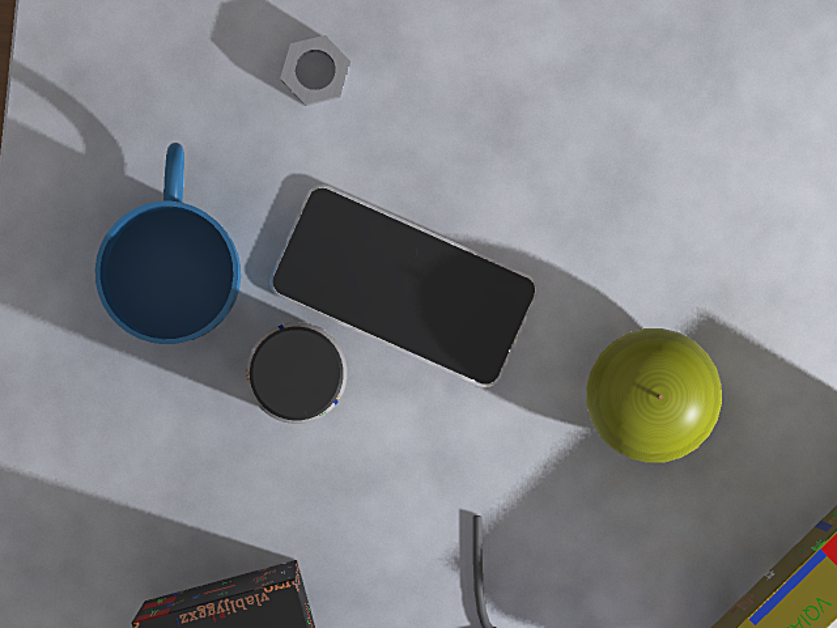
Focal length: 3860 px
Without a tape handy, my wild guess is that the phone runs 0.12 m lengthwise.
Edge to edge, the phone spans 0.07 m.
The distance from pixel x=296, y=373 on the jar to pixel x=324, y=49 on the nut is 0.23 m.
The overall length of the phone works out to 0.15 m.
